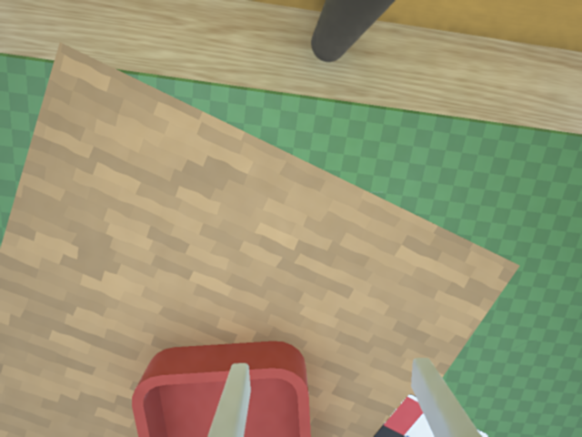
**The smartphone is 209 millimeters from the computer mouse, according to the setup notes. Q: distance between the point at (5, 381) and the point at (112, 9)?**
875 millimeters

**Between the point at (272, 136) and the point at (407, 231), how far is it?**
116 millimeters

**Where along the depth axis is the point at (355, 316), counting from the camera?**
270 millimeters

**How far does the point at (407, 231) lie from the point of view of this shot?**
253 millimeters

